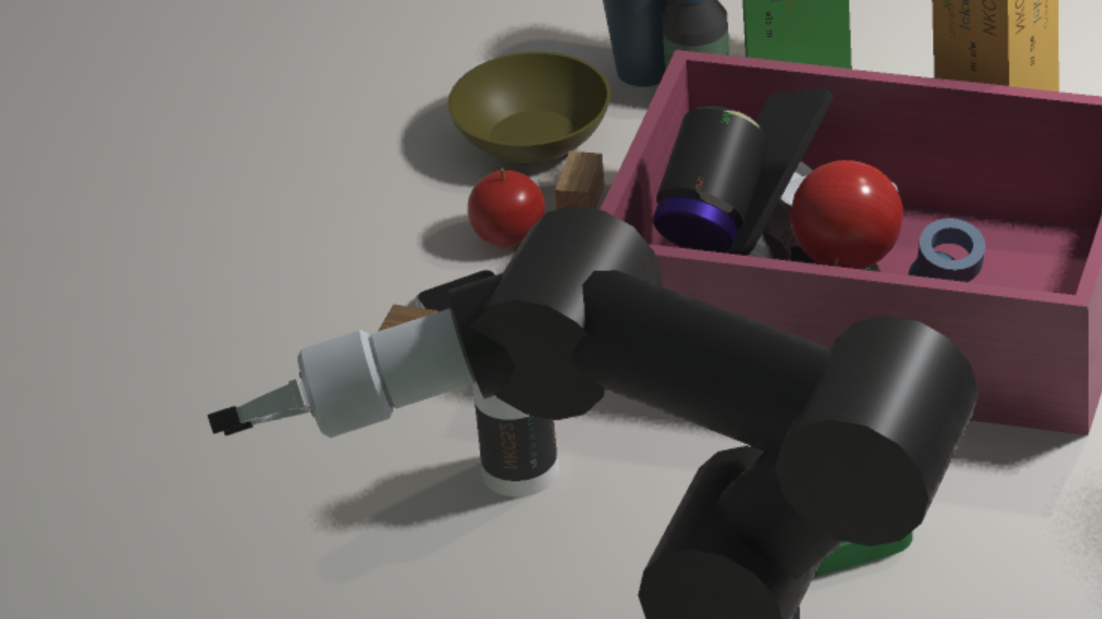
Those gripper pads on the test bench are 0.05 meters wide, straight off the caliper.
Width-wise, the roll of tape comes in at 0.05 meters.
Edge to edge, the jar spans 0.07 meters.
